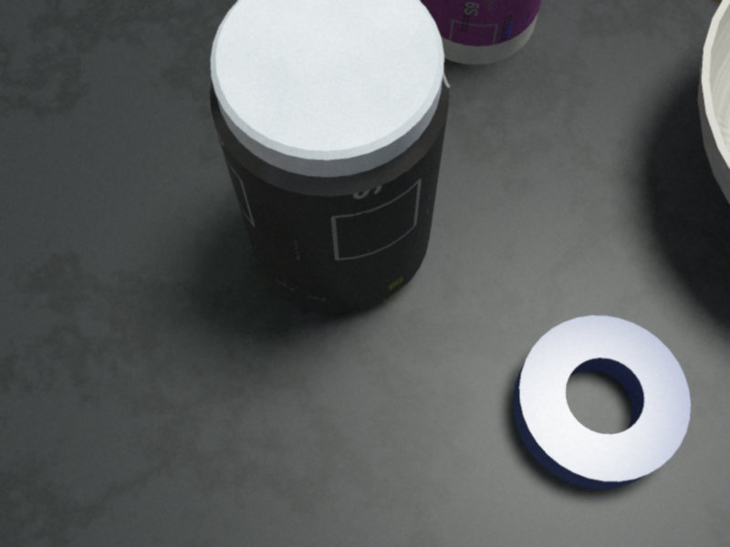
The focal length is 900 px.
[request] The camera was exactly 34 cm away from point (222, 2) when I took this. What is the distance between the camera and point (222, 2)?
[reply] 34 cm
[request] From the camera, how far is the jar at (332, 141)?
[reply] around 20.2 cm
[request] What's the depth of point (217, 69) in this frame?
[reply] around 20.9 cm
